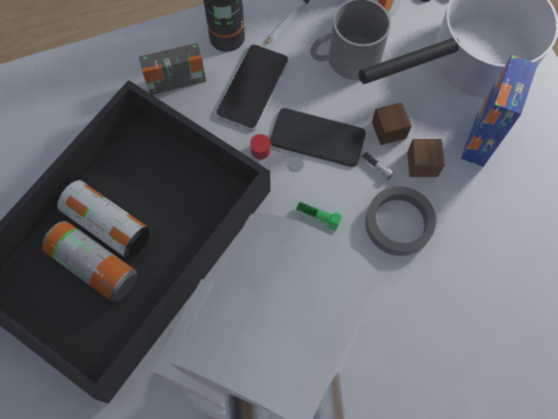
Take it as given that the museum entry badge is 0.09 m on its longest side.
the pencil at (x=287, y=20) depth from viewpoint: 1.09 m
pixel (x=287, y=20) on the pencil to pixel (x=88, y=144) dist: 0.39 m
